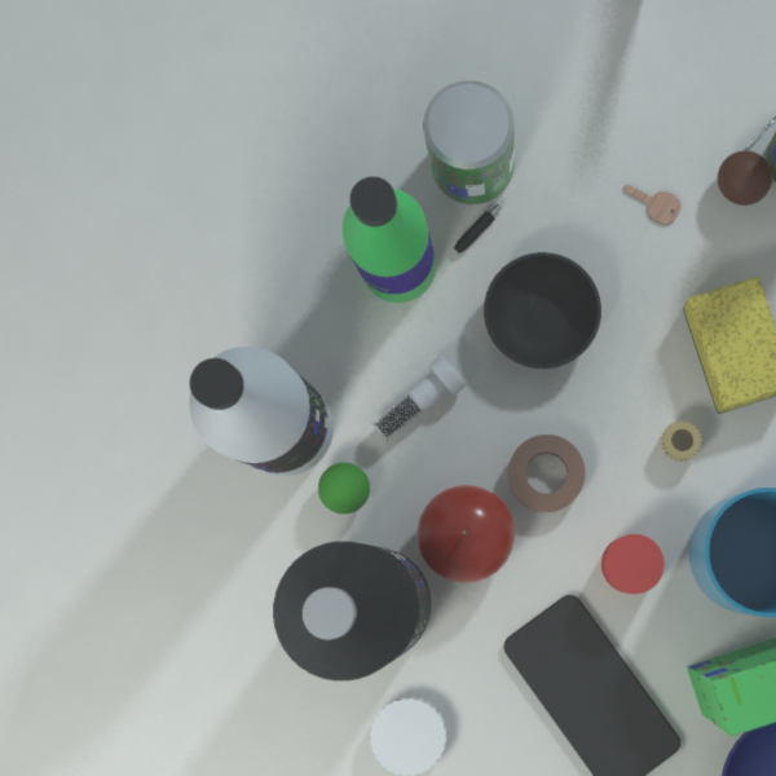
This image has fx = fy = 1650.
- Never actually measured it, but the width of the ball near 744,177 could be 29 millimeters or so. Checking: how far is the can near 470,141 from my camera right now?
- 1187 millimeters.
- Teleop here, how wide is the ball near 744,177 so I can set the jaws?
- 41 millimeters.
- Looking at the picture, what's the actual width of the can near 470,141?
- 63 millimeters.
